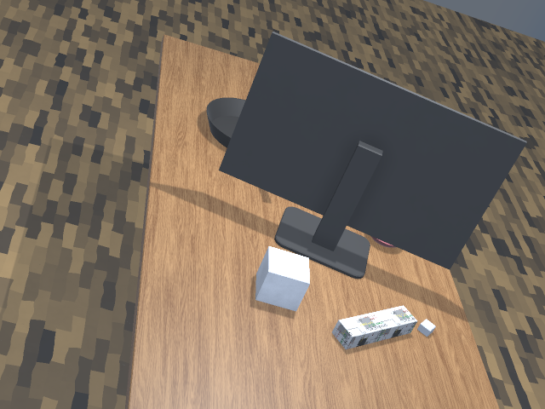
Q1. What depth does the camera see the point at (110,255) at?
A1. 2.87 metres

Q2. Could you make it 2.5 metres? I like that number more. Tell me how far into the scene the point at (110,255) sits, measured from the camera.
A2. 2.87 metres

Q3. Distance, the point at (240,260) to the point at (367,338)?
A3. 0.32 metres

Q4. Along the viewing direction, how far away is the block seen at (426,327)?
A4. 1.85 metres

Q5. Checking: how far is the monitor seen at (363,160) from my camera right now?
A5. 1.85 metres

